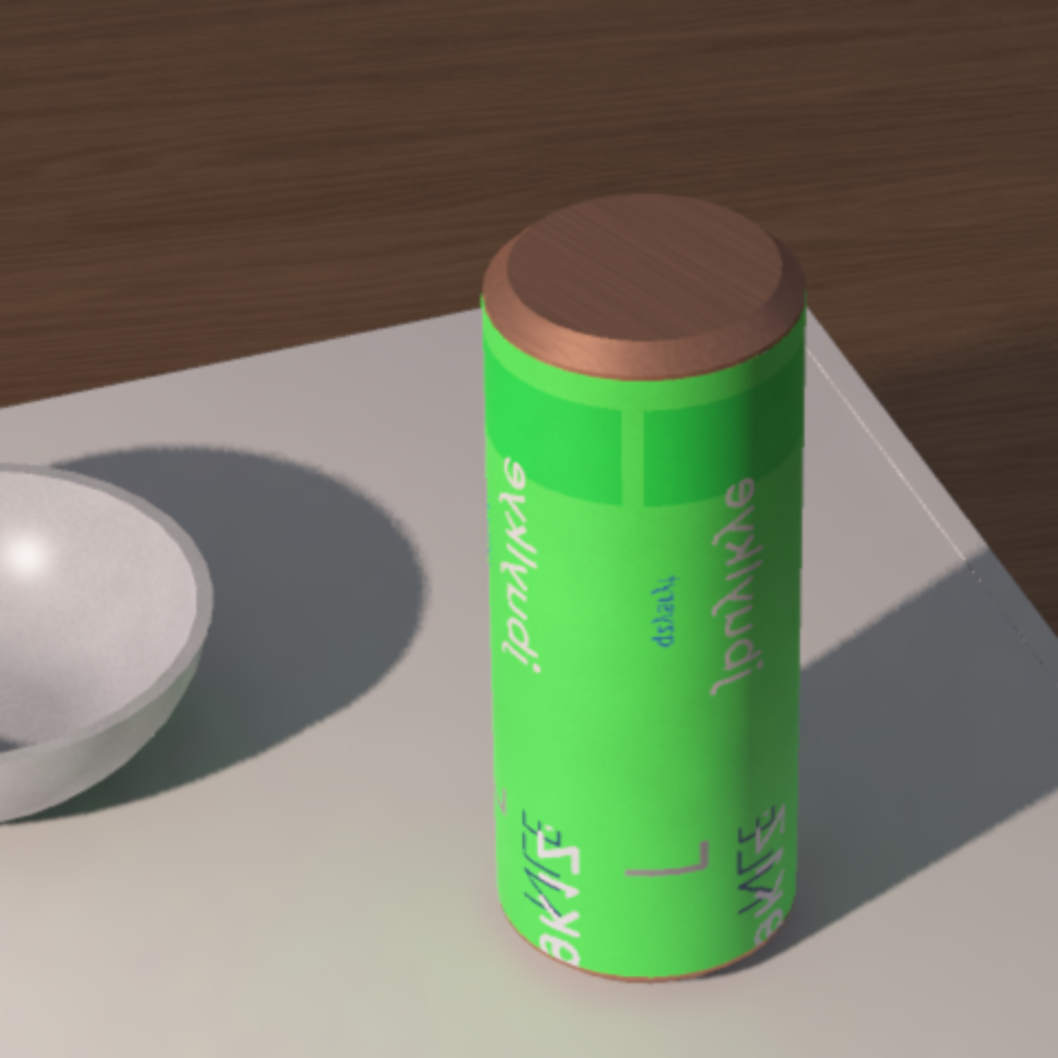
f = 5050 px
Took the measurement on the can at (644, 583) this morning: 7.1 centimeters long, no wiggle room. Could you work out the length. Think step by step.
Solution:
Actual span ≈ 7.1 cm (as stated)
There's nothing to calculate: the length is 7.1 cm.
